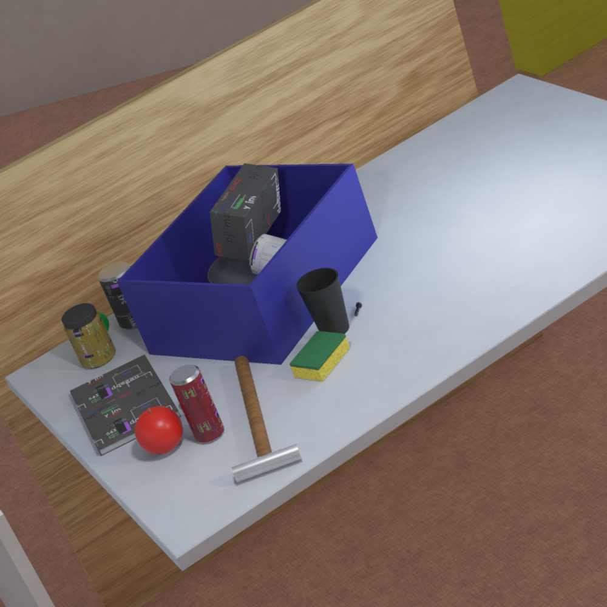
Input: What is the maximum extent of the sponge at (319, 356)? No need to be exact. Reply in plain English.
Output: The longest visible dimension of the sponge at (319, 356) is 0.1 m.
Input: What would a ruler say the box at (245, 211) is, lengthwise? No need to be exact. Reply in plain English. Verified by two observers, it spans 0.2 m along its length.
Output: The overall length of the box at (245, 211) works out to 0.2 m.
